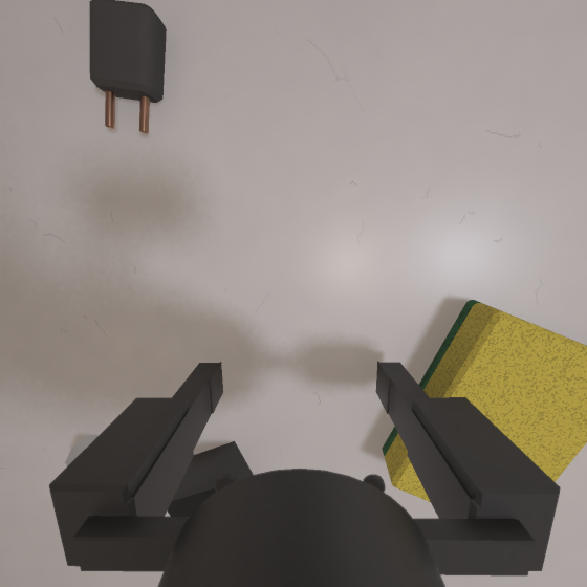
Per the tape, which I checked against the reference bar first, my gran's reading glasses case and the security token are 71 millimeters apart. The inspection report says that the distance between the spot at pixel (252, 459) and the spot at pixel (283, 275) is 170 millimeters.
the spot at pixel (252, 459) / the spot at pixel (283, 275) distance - 170 millimeters.
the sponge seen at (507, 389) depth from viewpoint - 167 millimeters.
